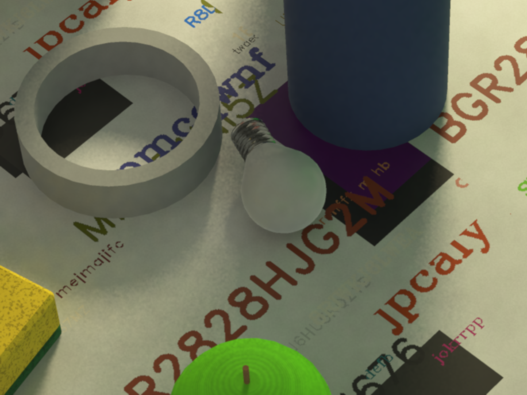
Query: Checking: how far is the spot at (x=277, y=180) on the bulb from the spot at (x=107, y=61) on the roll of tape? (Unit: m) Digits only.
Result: 0.126
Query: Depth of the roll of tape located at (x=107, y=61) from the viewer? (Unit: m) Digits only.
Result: 1.038
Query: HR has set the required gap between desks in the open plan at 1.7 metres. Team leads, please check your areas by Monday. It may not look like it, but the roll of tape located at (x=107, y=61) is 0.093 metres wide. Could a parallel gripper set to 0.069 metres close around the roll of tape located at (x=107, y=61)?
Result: no
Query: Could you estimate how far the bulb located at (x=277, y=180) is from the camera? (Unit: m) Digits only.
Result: 0.965
